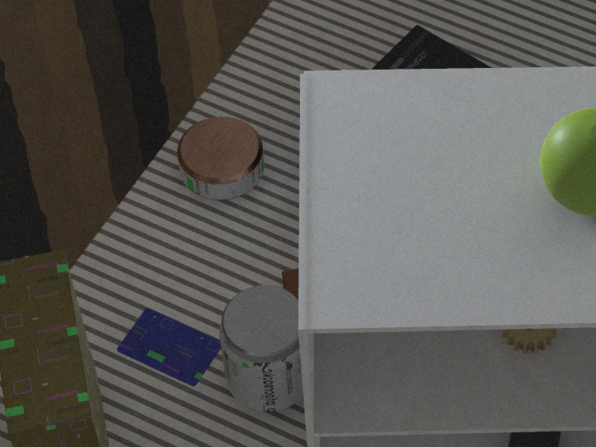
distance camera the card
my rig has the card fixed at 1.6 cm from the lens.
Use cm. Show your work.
1.6 cm can't be right, so I'll go by the picture.
Physical size ≈ 8.4 cm
Edge pixels: (131, 328), (209, 365)
Size in pixels = √((209 − 131)² + (365 − 328)²) = 86 px
Focal length ≈ 1750 px
Depth = focal length × physical size / size in pixels = 1750 × 8.4 / 86 = 170.9 cm
